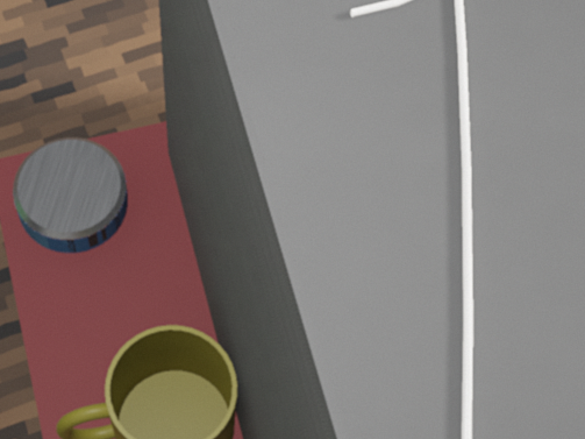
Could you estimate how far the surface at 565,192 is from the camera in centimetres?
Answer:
55.6 cm
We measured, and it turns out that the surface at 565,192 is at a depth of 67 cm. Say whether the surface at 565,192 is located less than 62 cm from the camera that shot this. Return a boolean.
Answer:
false
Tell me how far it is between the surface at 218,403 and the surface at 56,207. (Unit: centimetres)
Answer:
22.5 cm
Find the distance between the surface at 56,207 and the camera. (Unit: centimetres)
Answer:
113.8 cm
